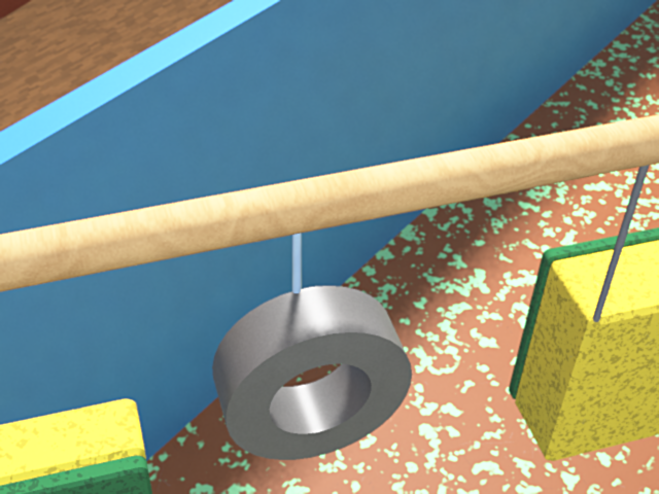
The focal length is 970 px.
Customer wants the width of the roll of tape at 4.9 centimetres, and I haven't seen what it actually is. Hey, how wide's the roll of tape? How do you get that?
Distance from the camera ≈ 28.4 cm
Edge pixels: (220, 402), (400, 342)
Apparent size = √((400 − 220)² + (402 − 342)²) = 190 px
Real size = distance from the camera × apparent size ÷ focal length = 28.4 × 190 ÷ 970 = 5.6 cm
